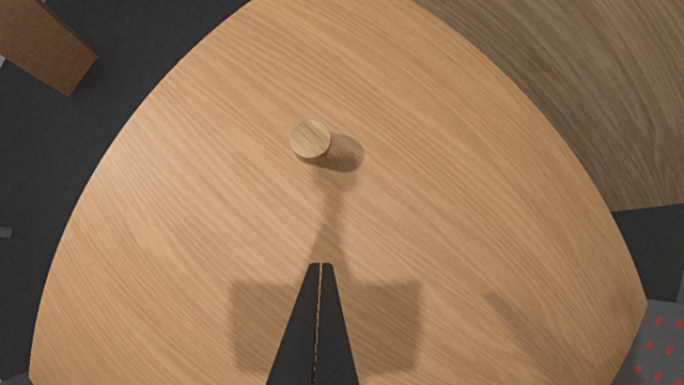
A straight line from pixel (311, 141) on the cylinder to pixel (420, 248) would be 12.9 centimeters long.
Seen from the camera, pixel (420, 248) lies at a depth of 21.9 centimeters.
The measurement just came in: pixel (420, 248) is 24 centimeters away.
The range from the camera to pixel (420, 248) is 24 centimeters.
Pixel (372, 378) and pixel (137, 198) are 31.1 centimeters apart.
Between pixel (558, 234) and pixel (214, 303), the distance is 40.6 centimeters.
